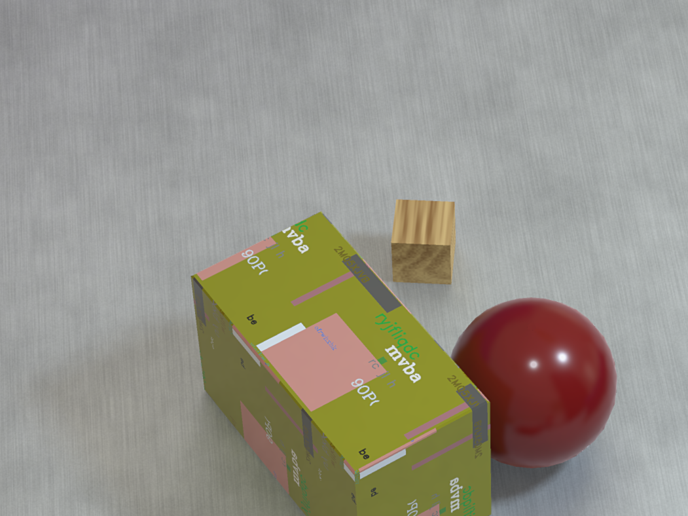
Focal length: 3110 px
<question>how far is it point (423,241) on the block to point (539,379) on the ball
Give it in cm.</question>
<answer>13 centimeters</answer>
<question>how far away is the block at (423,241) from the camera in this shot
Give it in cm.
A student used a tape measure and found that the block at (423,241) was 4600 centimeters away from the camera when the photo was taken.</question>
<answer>I think there's been a mix-up: it looks like 136 centimeters, not 4600 centimeters.</answer>
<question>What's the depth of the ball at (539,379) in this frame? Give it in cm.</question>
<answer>126 centimeters</answer>
